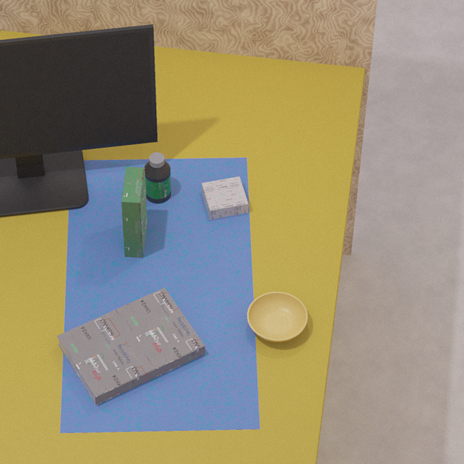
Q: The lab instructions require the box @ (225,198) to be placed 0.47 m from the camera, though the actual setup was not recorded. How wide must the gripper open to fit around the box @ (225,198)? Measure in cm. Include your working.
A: Depth ≈ 344.5 cm
Edges: (205, 201), (245, 194)
Apparent span = √((245 - 205)² + (201 - 194)²) = 41 px
Focal length ≈ 1720 px
Actual span = depth × apparent span / focal length = 344.5 × 41 / 1720 = 8.2 cm
